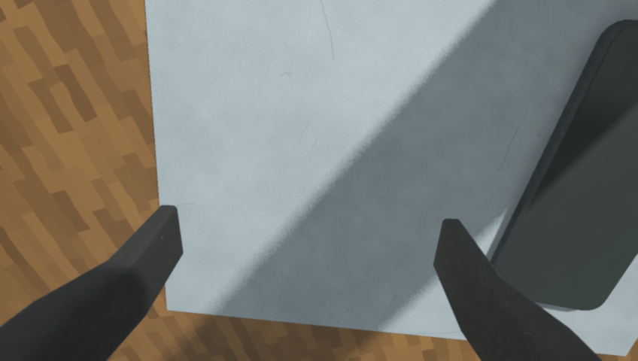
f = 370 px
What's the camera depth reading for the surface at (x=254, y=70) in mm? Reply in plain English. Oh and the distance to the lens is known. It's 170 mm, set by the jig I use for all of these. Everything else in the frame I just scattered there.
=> The range from the camera to the surface at (x=254, y=70) is 170 mm.
